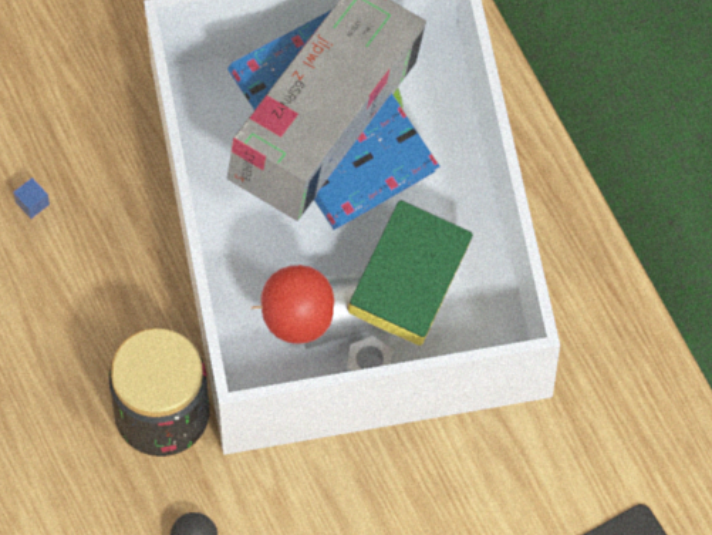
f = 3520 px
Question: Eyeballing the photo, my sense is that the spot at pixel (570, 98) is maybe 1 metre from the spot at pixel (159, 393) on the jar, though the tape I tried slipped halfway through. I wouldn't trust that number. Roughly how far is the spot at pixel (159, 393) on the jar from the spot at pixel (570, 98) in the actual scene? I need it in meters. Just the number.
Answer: 1.34

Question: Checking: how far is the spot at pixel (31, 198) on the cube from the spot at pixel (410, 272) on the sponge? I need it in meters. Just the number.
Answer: 0.36

